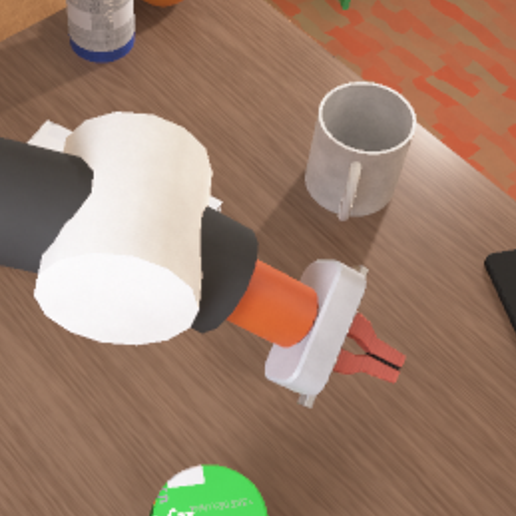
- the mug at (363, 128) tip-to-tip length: 12.3cm
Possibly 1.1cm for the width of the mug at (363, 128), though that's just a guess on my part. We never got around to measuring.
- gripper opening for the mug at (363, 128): 8.3cm
